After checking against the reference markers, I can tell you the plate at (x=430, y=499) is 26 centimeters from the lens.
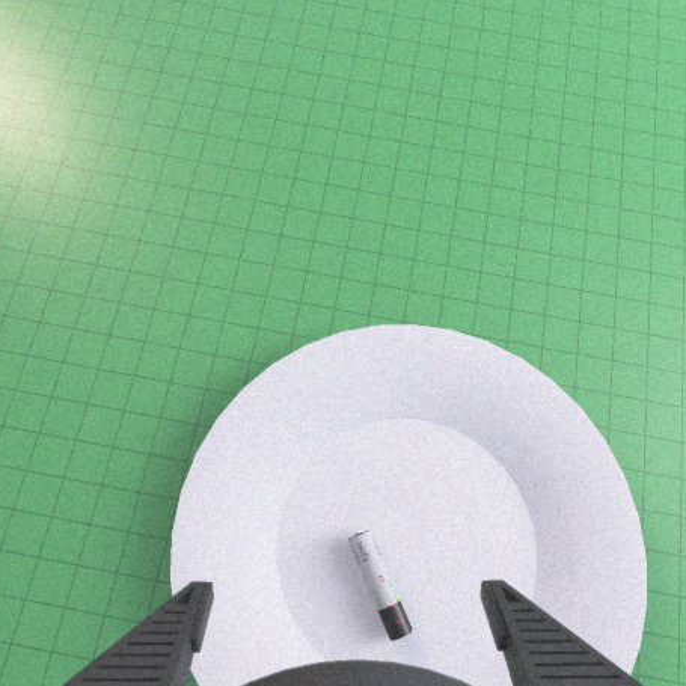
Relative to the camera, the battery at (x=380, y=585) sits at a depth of 23.7 centimeters.
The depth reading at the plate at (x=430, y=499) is 26 centimeters.
